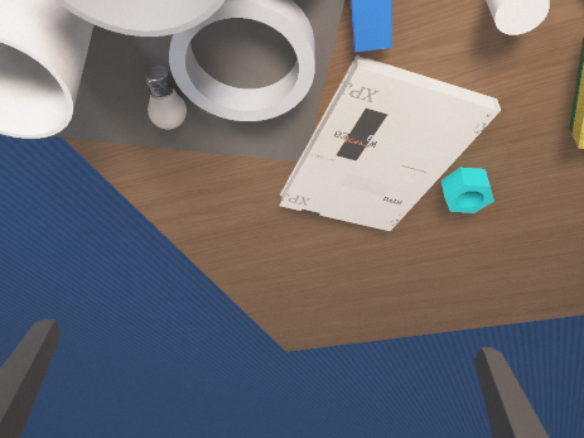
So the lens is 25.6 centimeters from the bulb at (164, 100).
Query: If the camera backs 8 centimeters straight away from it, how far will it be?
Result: 33.6 centimeters
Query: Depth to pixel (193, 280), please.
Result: 144 centimeters
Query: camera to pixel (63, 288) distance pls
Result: 149.6 centimeters
